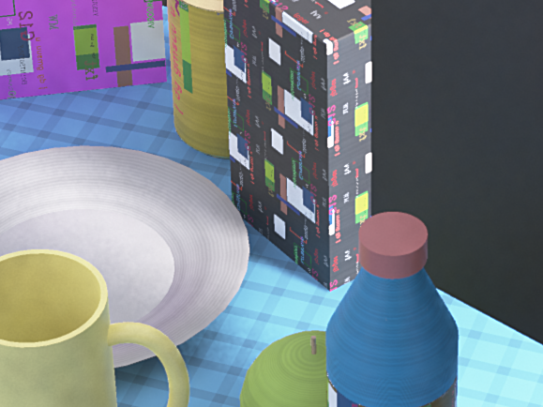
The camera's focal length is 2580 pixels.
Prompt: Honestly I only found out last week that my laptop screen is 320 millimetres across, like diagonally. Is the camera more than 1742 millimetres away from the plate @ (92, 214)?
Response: no

